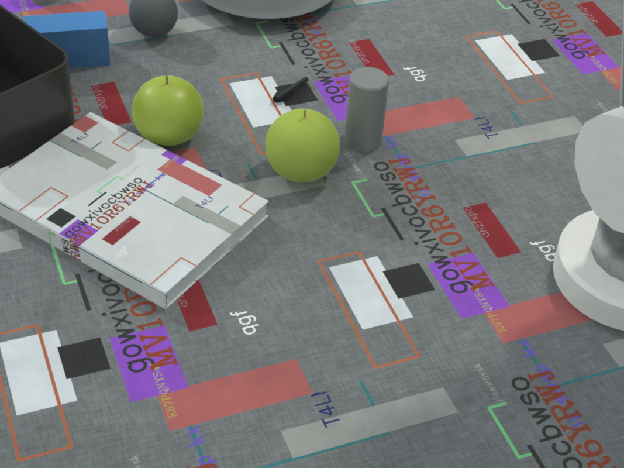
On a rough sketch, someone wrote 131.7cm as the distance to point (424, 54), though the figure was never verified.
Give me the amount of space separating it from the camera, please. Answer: 138.5cm.
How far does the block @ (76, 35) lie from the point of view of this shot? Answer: 130.2cm.
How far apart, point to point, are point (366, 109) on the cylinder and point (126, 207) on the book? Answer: 26.6cm.
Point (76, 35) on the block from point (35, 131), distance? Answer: 15.3cm.
